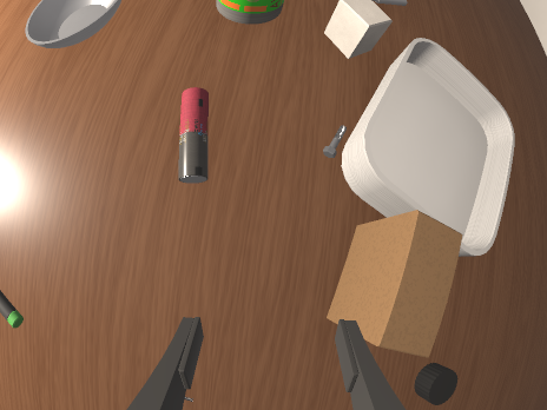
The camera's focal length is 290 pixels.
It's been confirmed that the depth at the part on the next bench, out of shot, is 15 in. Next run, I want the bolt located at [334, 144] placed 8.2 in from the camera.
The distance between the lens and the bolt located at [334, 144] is 8.7 in.
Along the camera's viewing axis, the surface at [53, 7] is 7.7 in out.
